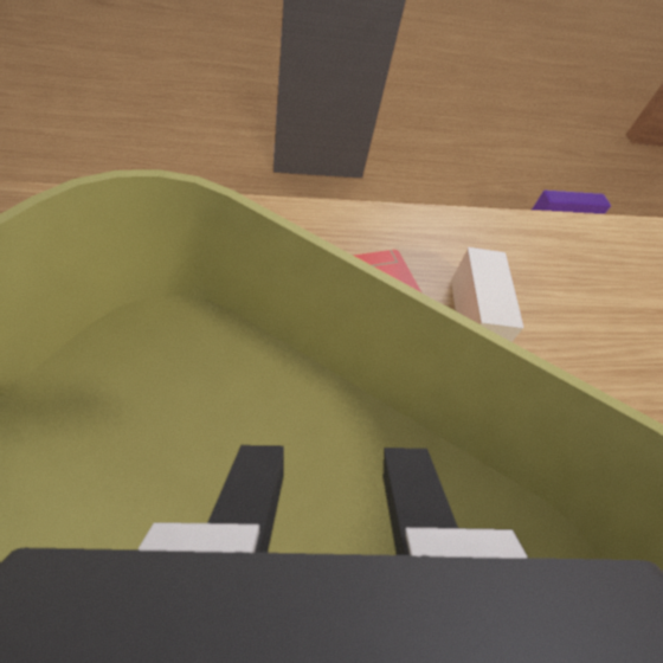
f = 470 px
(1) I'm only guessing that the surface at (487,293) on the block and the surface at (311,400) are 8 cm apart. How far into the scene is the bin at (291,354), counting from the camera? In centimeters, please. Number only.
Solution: 26
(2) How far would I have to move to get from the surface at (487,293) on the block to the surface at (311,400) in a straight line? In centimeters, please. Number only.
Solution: 12
